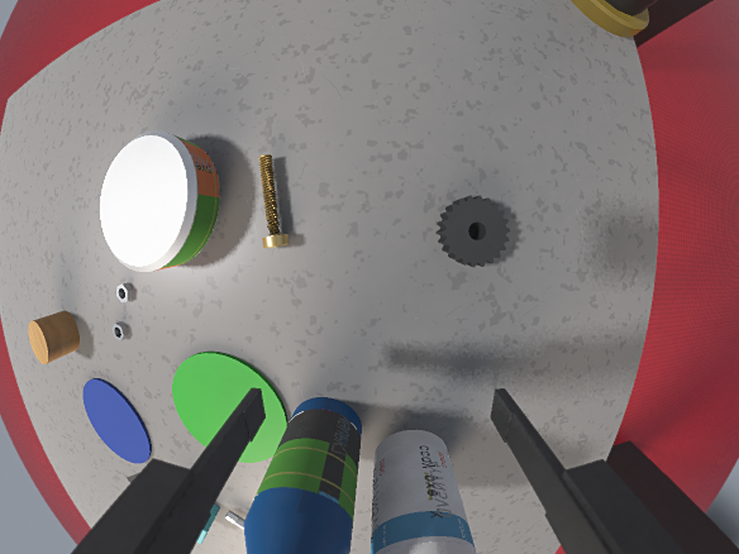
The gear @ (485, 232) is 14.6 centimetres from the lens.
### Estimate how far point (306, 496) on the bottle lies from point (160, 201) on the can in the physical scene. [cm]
I get 15.3 centimeters.

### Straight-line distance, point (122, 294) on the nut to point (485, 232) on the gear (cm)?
23.7 centimeters

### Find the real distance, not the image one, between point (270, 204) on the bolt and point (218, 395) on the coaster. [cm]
Straight line: 12.7 centimeters.

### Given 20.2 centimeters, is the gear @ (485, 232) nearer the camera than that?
Yes.

